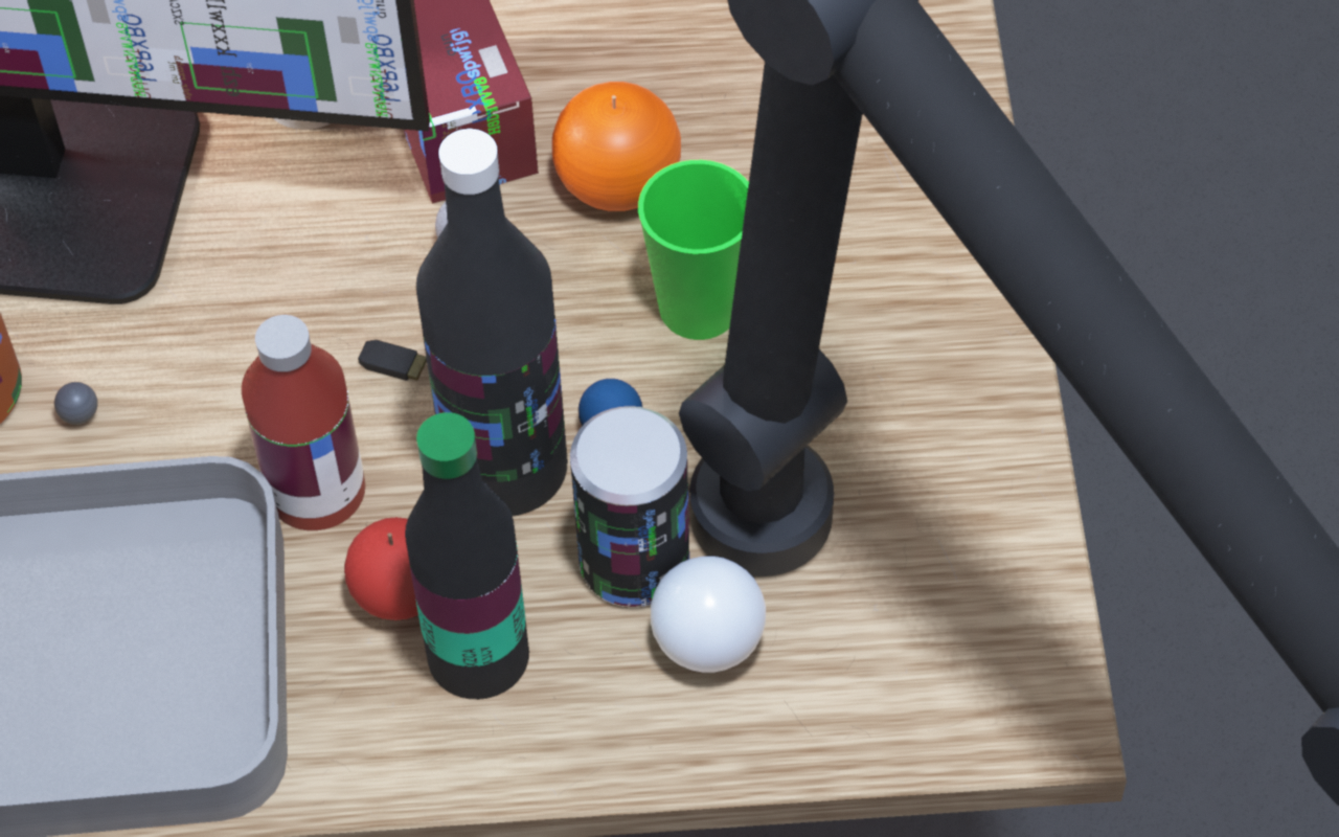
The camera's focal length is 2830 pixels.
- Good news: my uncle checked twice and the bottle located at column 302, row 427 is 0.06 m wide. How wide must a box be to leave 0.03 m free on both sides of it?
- 0.12 m.
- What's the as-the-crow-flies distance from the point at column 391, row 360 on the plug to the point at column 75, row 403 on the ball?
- 0.2 m.
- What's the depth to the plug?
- 1.8 m.
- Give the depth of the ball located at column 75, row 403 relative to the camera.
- 1.77 m.
